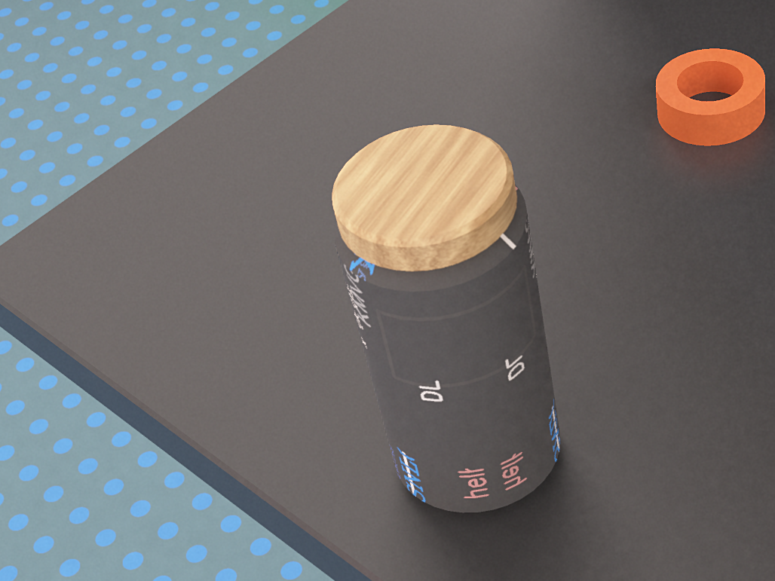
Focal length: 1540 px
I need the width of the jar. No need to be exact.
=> My estimate is 7 cm.
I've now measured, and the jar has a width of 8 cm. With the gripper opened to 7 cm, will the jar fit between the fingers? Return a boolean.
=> False
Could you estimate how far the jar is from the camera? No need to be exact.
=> Depth: 63 cm.
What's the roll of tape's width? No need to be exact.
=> 6 cm wide.
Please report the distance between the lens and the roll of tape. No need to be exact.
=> The depth is 88 cm.
